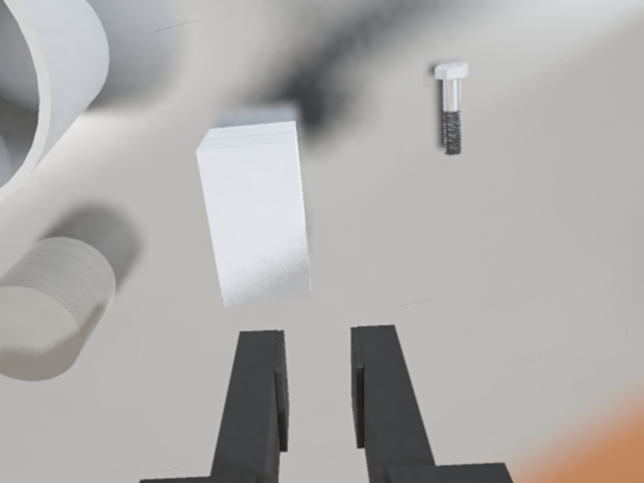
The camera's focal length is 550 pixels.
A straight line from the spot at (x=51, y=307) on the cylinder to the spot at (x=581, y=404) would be 0.294 meters long.
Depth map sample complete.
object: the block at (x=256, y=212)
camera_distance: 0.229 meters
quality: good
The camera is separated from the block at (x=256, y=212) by 0.229 meters.
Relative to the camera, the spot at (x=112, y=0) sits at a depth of 0.231 meters.
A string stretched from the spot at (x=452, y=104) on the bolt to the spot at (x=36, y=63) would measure 0.166 meters.
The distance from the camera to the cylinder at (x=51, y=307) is 0.23 meters.
